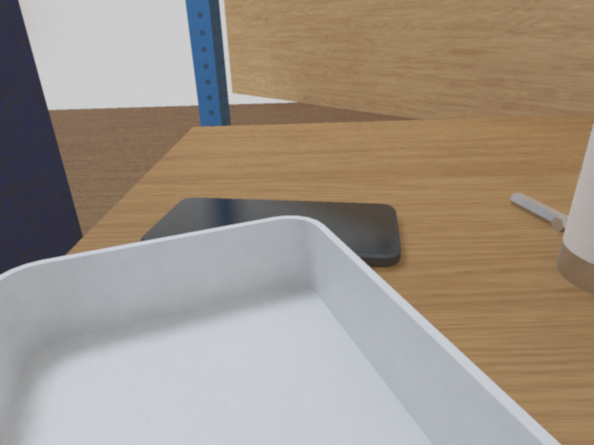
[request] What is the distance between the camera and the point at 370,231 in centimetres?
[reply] Along the camera's viewing axis, the point at 370,231 is 24.8 centimetres out.
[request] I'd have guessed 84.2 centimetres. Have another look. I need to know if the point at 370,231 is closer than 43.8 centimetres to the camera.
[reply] yep
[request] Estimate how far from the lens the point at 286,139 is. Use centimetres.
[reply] The point at 286,139 is at a depth of 48.3 centimetres.
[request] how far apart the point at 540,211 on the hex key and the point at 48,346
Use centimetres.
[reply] The vector from the point at 540,211 on the hex key to the point at 48,346 has a length of 28 centimetres.
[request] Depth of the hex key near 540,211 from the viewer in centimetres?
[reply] The camera is separated from the hex key near 540,211 by 27 centimetres.
